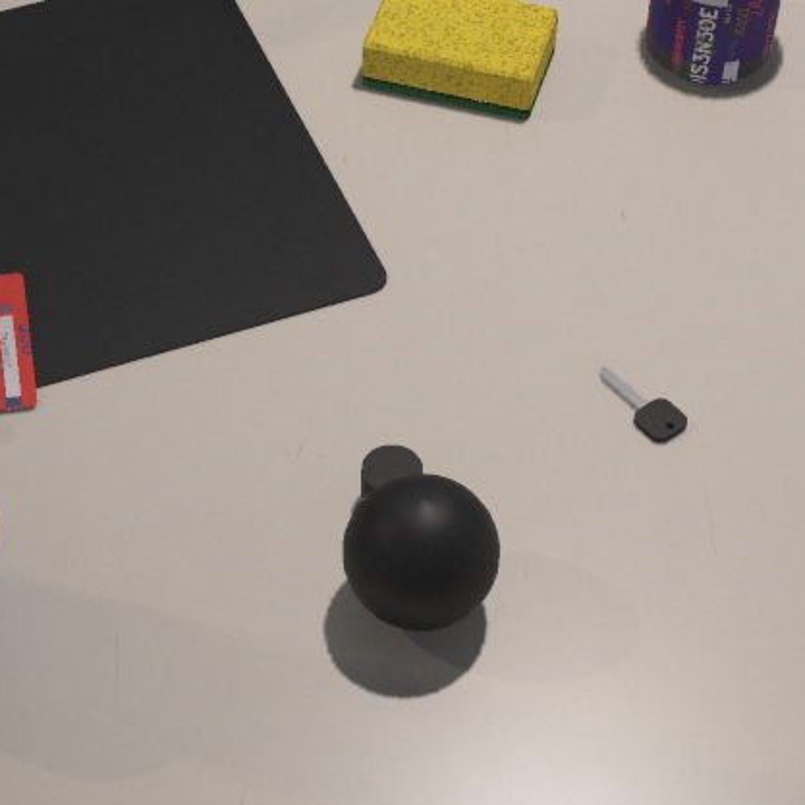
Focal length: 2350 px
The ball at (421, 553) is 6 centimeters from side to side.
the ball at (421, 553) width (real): 6 centimeters
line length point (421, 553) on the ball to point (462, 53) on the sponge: 32 centimeters
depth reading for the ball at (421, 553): 89 centimeters
